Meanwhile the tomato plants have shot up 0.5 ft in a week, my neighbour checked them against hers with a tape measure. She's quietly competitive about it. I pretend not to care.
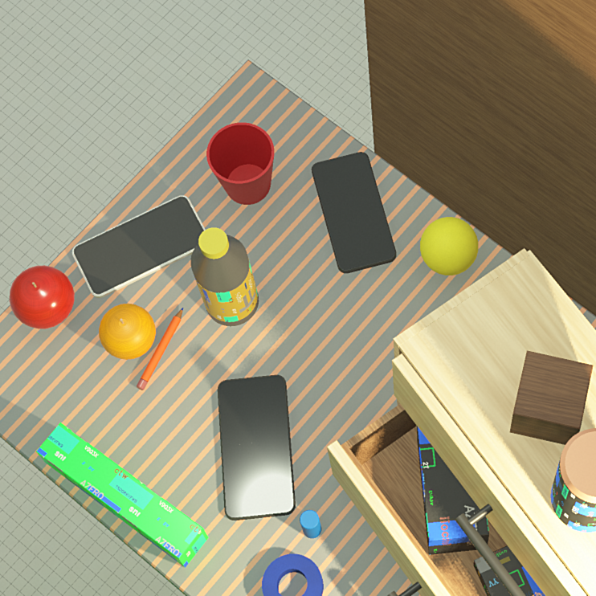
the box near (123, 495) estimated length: 0.7 ft
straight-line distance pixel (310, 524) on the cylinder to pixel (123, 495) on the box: 0.7 ft
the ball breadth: 0.2 ft
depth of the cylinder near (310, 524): 5.6 ft
